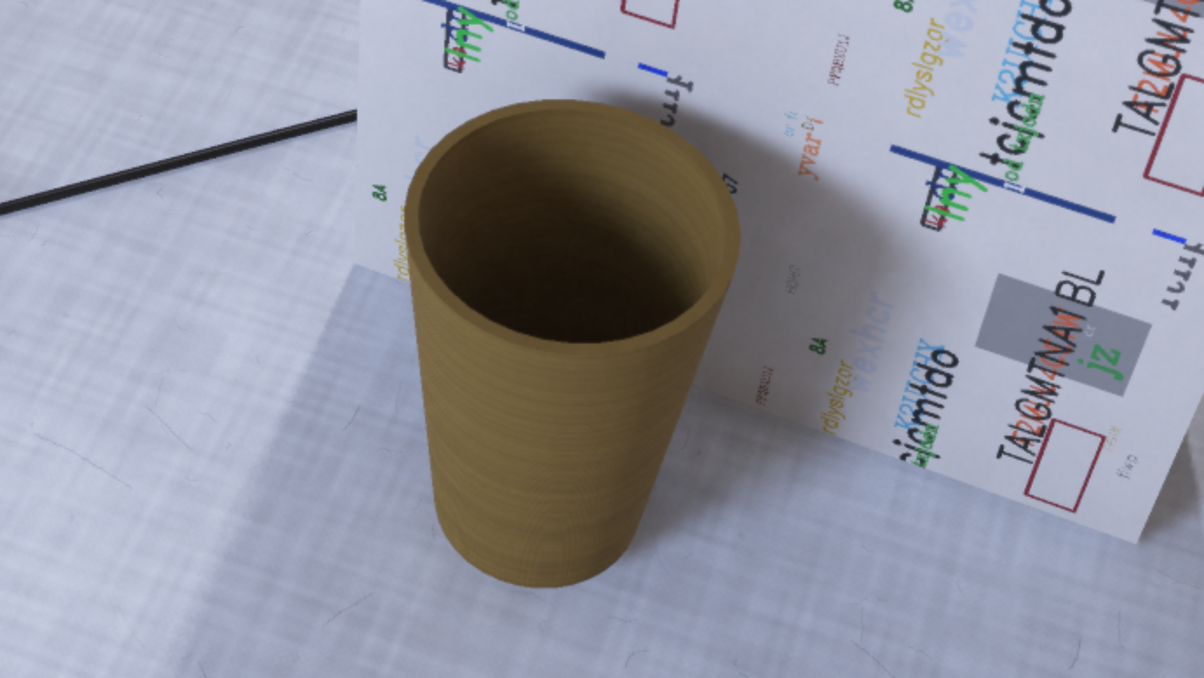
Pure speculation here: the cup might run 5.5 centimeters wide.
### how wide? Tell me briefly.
About 6.4 centimeters across.

